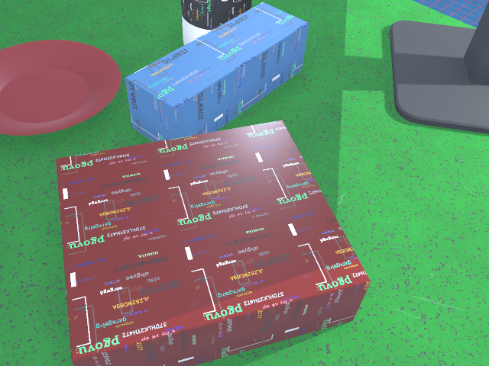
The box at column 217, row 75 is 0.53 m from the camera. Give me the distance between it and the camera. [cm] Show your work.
Depth ≈ 53.0 cm, as given
There's nothing to calculate: the depth is 53.0 cm.
